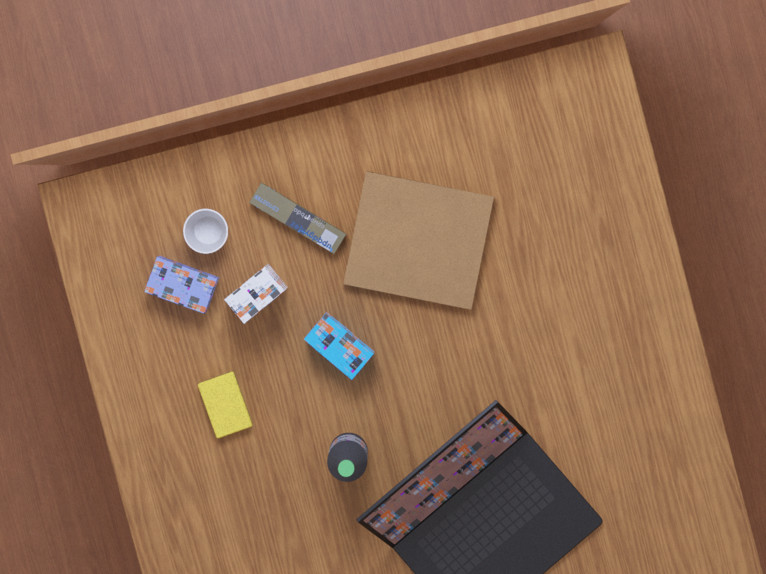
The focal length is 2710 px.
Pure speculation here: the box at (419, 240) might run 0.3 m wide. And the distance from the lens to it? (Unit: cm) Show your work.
True size ≈ 25.4 cm
Endpoints: (355, 227), (482, 253)
Size in pixels = √((482 − 355)² + (253 − 227)²) = 130 px
Depth = focal length × true size / size in pixels = 2710 × 25.4 / 130 = 529.5 cm
